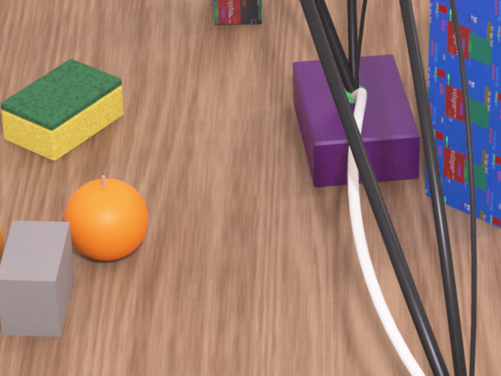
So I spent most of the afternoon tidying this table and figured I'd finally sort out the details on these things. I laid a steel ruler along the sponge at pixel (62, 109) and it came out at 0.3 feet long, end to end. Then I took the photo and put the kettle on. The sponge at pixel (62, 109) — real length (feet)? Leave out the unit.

0.3

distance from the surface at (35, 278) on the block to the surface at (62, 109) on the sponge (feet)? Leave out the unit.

0.7

